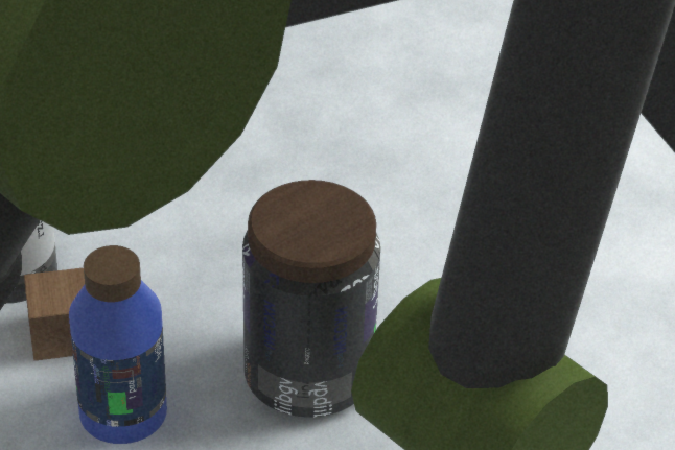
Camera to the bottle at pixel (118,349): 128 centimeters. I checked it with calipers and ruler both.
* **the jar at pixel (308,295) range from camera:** 128 centimeters.
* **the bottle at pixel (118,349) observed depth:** 128 centimeters.
